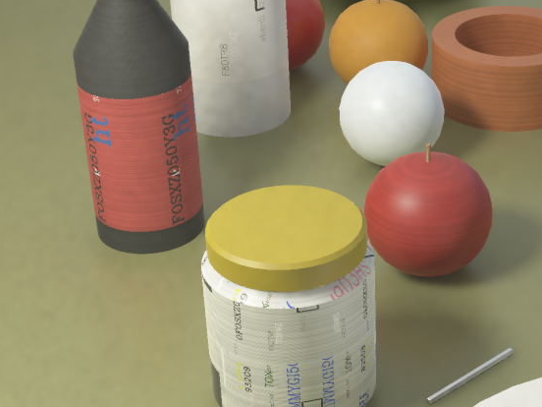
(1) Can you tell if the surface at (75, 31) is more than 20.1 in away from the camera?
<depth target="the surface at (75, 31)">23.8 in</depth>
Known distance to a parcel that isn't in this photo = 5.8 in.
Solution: yes
